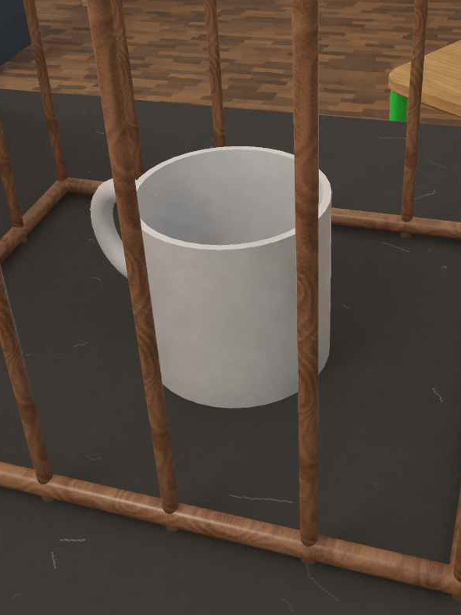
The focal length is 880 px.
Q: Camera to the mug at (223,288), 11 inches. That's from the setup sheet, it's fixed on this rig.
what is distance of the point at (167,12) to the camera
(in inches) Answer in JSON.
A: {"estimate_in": 110.4}
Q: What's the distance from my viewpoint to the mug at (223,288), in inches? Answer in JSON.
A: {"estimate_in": 11}
